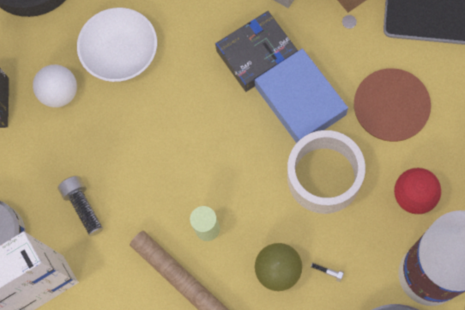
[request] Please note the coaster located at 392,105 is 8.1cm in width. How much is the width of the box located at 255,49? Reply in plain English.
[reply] 7.1cm wide.
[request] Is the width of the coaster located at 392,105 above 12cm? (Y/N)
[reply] N
